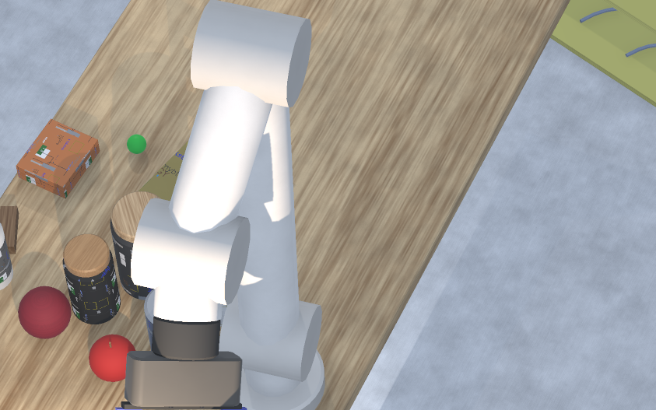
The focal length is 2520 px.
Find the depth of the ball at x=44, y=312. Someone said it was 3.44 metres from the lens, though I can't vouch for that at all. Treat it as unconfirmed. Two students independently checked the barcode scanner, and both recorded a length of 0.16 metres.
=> 3.15 metres
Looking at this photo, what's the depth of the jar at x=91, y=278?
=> 3.12 metres
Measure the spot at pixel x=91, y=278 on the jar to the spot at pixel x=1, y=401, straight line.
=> 0.2 metres
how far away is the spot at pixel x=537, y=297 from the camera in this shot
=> 4.18 metres
